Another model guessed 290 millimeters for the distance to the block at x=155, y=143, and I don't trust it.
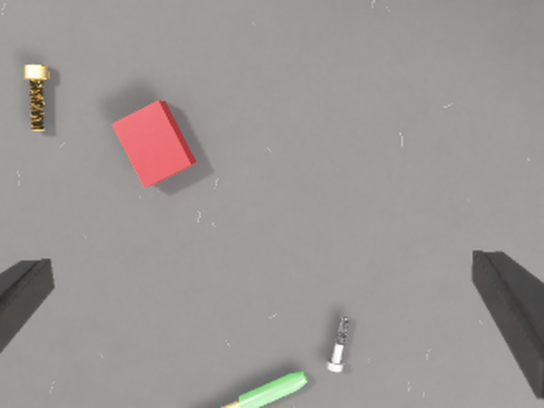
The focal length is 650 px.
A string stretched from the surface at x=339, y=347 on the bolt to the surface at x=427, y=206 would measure 91 millimeters.
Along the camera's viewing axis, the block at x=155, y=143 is 349 millimeters out.
